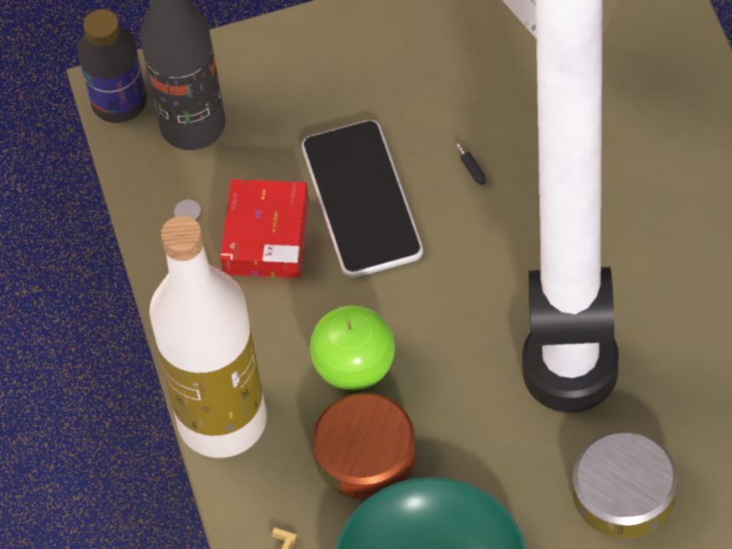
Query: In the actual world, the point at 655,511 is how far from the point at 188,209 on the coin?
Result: Estimated: 0.51 metres.
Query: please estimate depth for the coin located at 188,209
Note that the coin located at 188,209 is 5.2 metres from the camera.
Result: Based on your figure, 5.2 metres.
